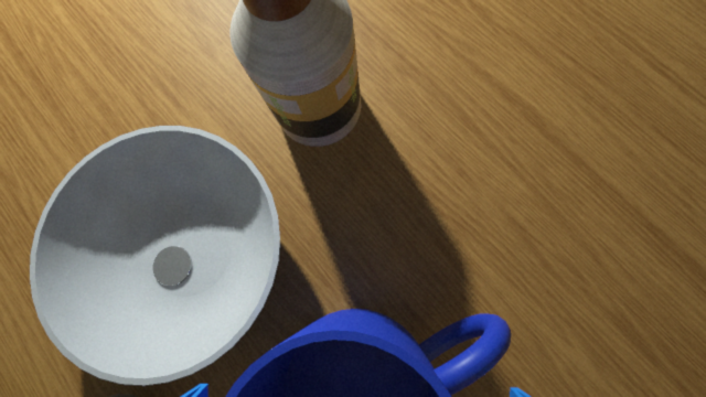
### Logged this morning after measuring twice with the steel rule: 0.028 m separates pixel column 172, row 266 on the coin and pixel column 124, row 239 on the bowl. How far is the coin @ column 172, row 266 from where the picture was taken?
0.18 m.

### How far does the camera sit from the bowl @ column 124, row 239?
0.183 m.

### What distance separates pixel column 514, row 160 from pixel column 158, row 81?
0.193 m.

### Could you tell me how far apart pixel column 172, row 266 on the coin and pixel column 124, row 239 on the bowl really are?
0.028 m.

